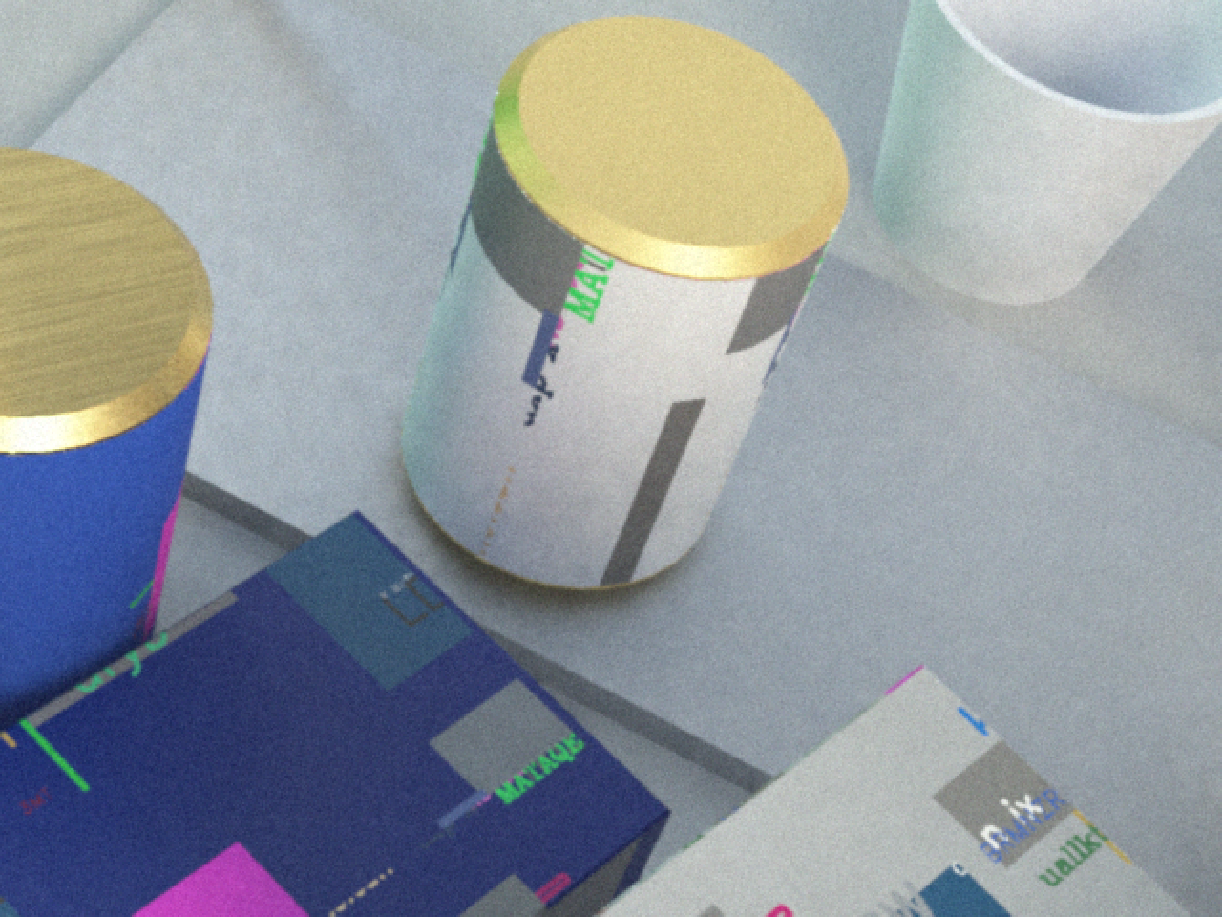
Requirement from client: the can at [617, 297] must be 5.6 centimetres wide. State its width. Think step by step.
Distance ≈ 54.5 cm
Edges: (451, 256), (781, 352)
Apparent span = √((781 − 451)² + (352 − 256)²) = 344 px
Focal length ≈ 2630 px
Physical span = distance × apparent span / focal length = 54.5 × 344 / 2630 = 7.1 cm
